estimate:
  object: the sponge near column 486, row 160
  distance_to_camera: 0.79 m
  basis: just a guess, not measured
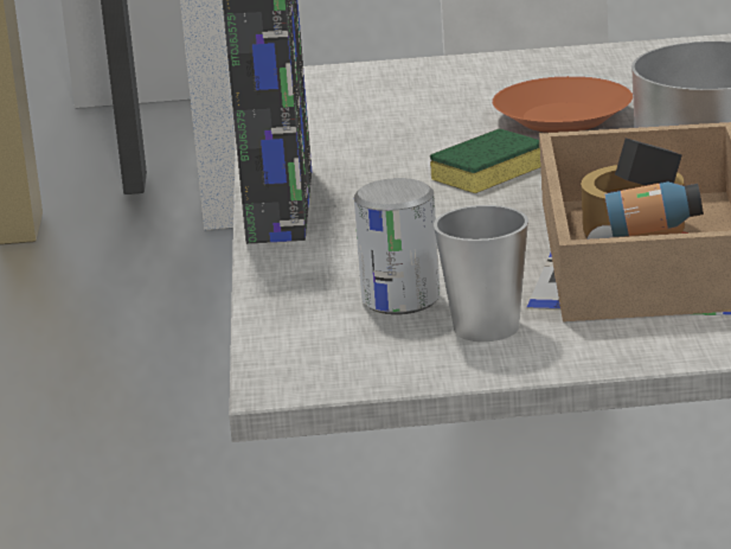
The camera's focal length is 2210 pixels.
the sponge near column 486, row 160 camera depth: 2.32 m.
